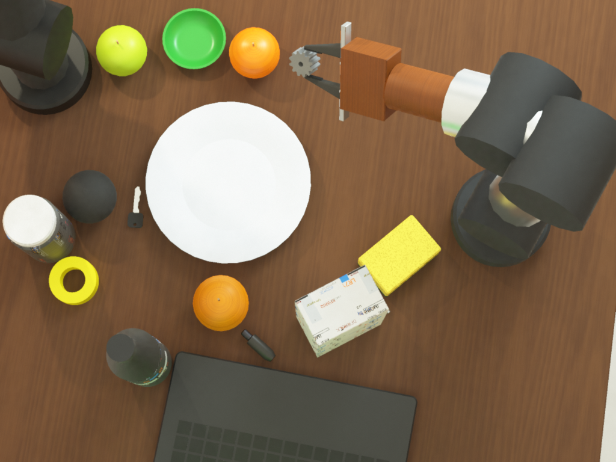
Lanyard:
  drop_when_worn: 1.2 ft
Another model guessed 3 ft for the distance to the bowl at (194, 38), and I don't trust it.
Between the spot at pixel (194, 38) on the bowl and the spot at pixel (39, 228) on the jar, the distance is 1 ft.
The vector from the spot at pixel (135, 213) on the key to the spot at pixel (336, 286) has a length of 1 ft.
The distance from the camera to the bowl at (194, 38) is 5 ft.
